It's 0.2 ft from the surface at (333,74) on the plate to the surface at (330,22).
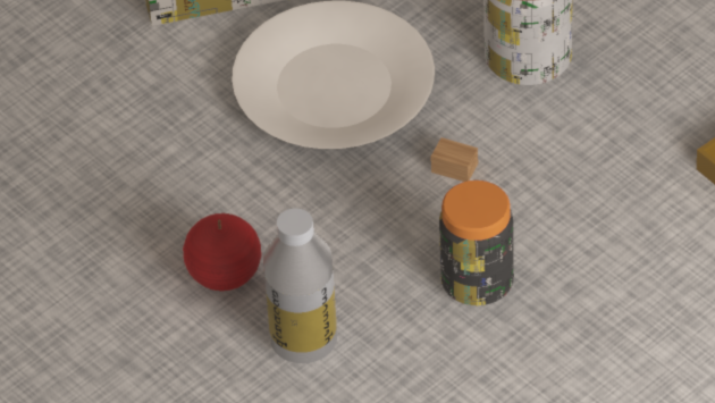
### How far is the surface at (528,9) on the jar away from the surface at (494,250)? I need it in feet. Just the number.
0.9

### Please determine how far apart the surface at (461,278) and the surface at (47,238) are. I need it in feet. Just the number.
1.3

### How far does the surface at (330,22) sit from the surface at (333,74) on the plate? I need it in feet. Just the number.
0.2

